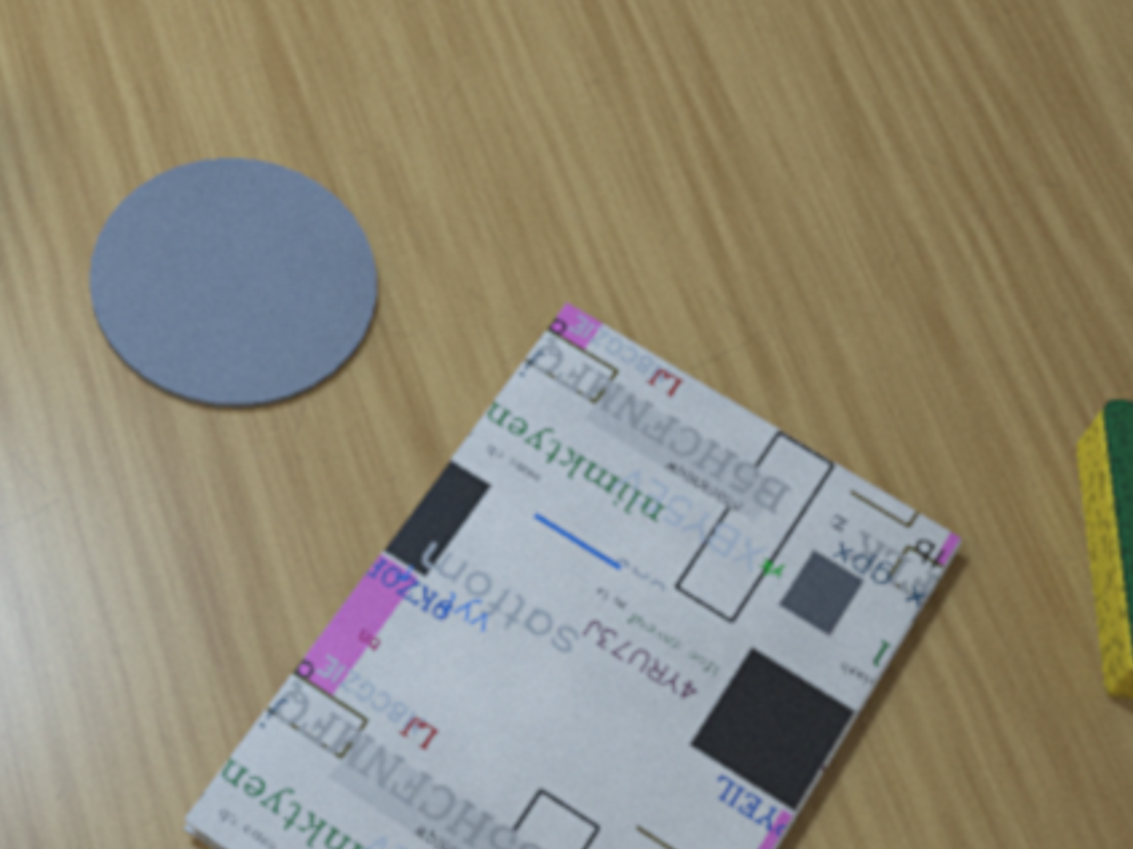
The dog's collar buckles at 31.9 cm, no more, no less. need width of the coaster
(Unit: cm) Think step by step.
Depth: about 80.6 cm
Edges: (89, 283), (373, 283)
Apparent size = 373 - 89 = 284 px
Focal length: about 2420 px
Actual size = depth * apparent size / focal length = 80.6 * 284 / 2420 = 9.5 cm
